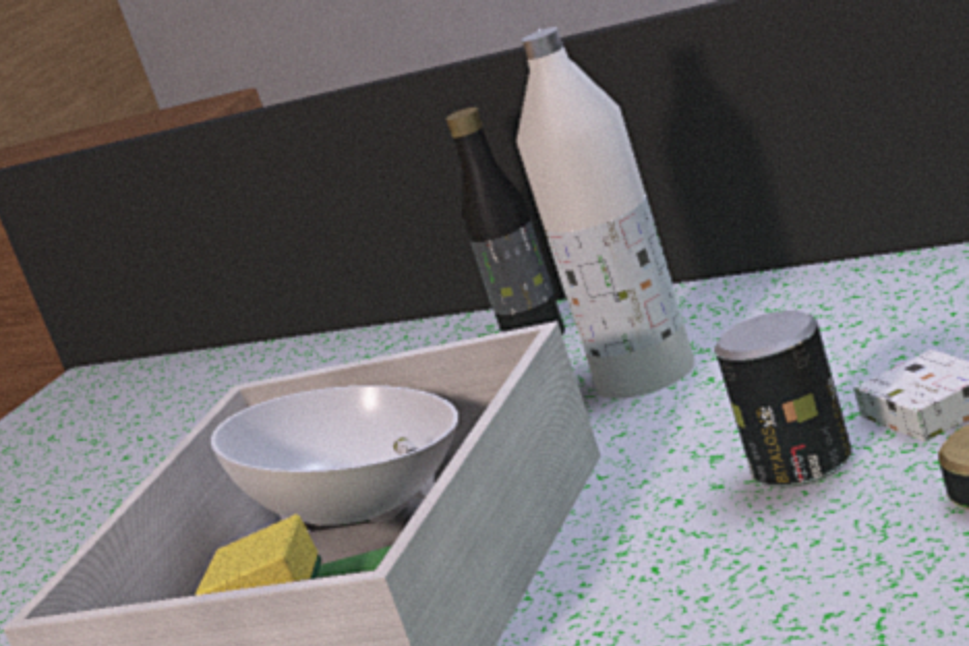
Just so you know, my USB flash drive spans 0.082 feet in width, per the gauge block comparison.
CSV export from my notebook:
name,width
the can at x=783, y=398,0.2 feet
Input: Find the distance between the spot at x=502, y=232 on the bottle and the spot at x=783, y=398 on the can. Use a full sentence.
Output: Between the spot at x=502, y=232 on the bottle and the spot at x=783, y=398 on the can, the distance is 1.4 feet.
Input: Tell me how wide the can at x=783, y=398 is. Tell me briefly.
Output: In reality, the can at x=783, y=398 is 0.2 feet wide.
